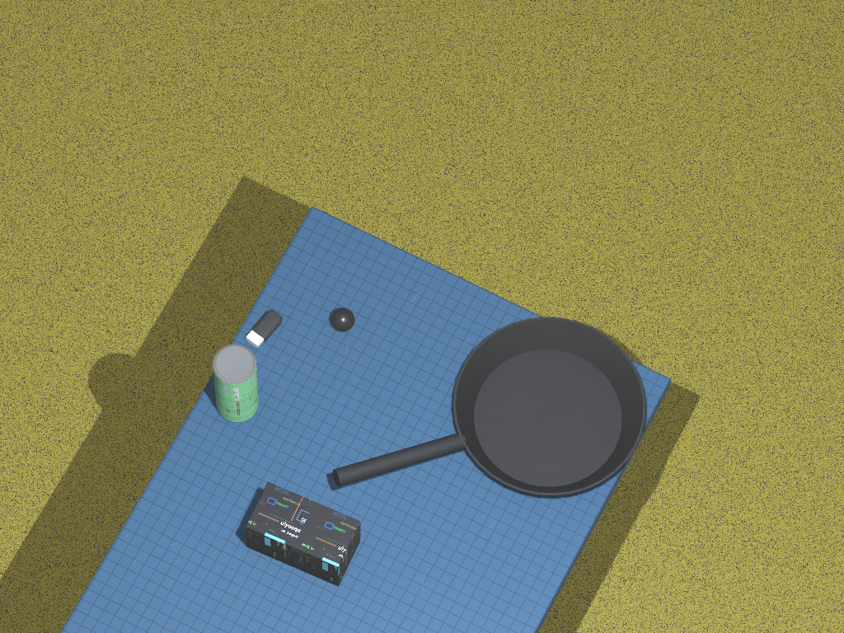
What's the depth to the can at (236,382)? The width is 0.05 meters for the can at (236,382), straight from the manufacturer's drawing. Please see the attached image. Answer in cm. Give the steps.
Physical span = 5.0 cm (as stated)
Edges: (214, 384), (256, 381)
Span in the image = sqrt((256 - 214)^2 + (384 - 381)^2) = 42 px
Focal length ≈ 3710 px
Distance = focal length * physical span / span in the image = 3710 * 5.0 / 42 = 441.7 cm
